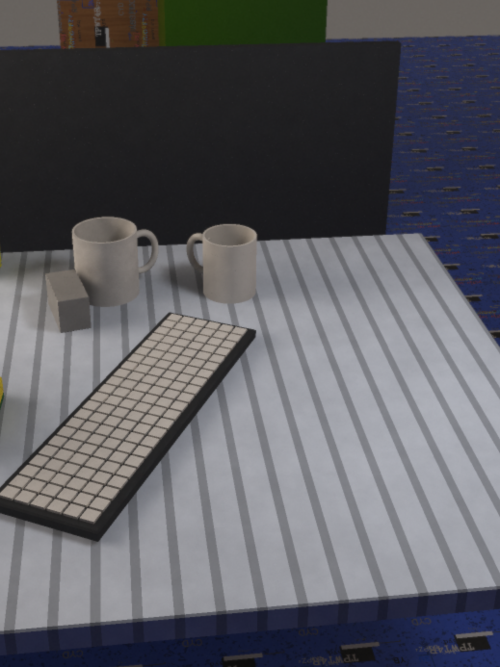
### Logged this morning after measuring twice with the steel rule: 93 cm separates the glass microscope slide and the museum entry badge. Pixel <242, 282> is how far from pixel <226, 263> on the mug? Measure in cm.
3.9

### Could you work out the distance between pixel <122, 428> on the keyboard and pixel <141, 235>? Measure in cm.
39

